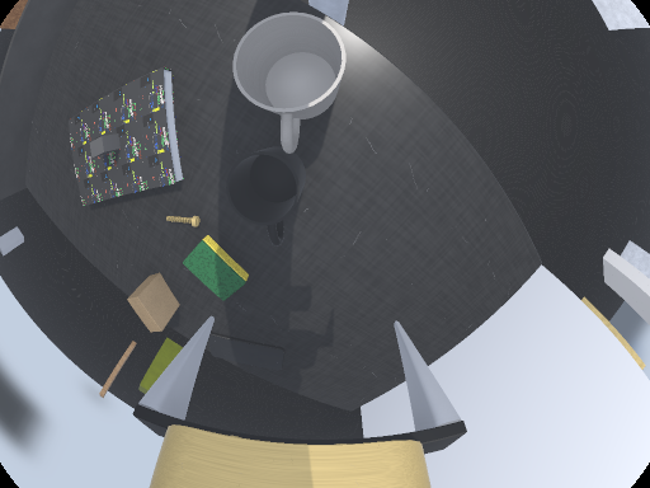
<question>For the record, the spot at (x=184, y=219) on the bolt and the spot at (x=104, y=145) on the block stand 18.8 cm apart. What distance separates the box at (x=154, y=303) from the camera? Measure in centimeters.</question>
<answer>That's 37.2 cm.</answer>
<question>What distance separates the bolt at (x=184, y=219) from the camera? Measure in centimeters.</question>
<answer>35 cm.</answer>
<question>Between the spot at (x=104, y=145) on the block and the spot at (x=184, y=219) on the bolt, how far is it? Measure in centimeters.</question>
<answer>Straight line: 18.8 cm.</answer>
